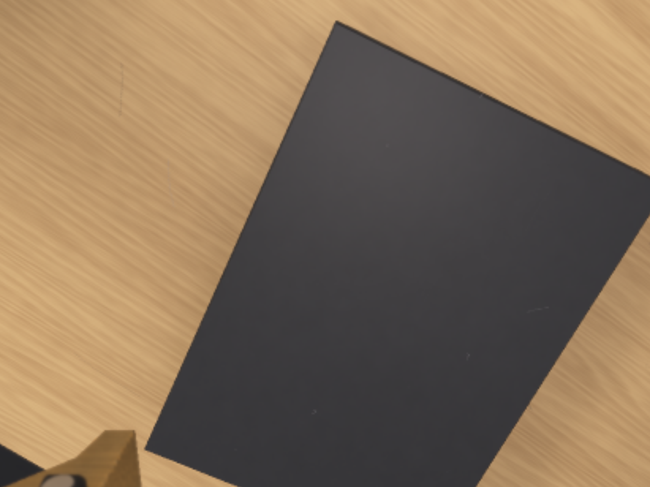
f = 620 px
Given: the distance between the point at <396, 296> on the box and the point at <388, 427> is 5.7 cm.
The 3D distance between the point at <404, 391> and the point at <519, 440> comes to 7 cm.
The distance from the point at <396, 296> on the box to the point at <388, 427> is 5.7 cm.
